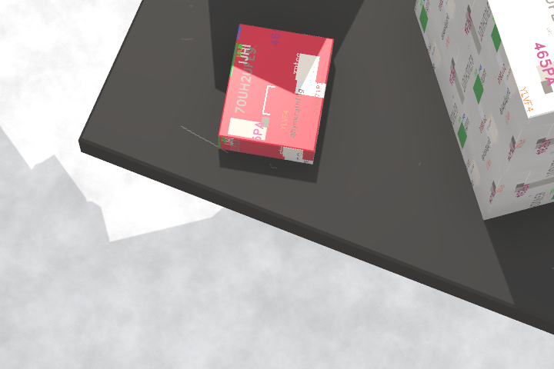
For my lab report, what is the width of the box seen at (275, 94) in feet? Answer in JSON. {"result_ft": 0.2}
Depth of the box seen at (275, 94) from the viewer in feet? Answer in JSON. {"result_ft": 4.1}
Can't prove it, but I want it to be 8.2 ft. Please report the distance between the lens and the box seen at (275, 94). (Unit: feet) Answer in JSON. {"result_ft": 4.1}
